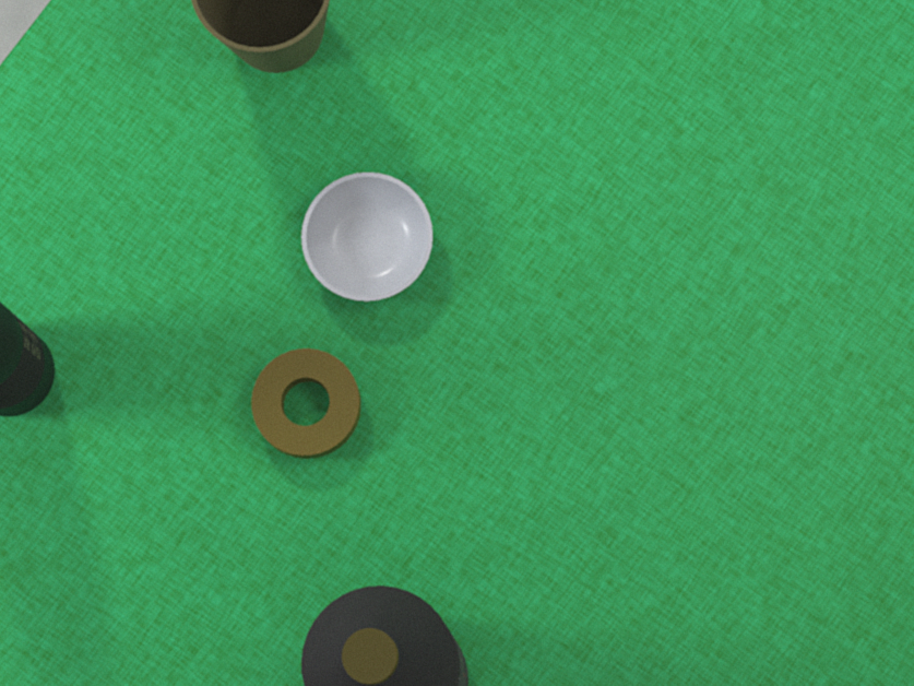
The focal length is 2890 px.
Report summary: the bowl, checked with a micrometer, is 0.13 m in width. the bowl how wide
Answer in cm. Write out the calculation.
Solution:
True size = 13.0 cm (as stated)
No estimate is needed, so the answer is 13.0 cm.
